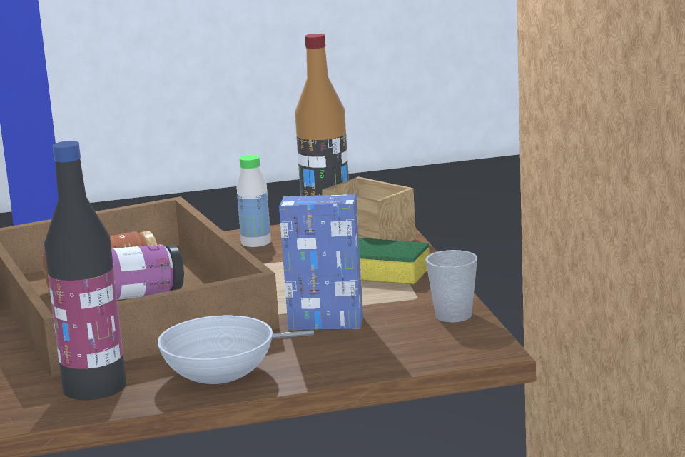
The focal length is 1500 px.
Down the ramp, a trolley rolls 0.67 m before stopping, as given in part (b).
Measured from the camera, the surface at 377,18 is 4.97 m away.
